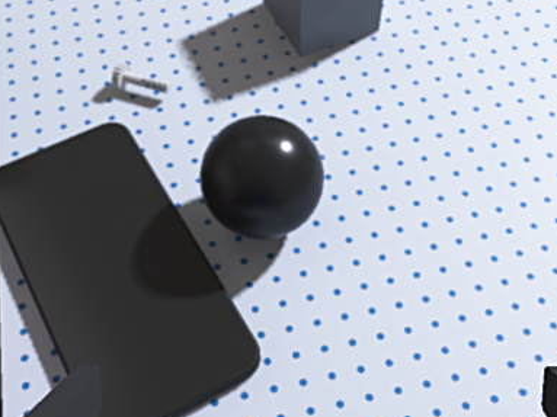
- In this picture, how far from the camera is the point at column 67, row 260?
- 33.1 cm
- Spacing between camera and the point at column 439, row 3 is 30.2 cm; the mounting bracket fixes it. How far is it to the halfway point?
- 15.1 cm
